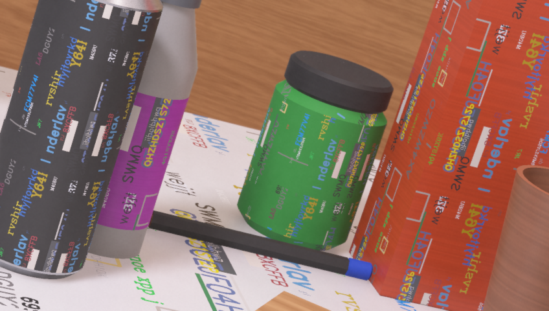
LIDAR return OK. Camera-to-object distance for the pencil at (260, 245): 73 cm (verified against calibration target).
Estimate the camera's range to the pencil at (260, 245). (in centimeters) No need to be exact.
73 cm.
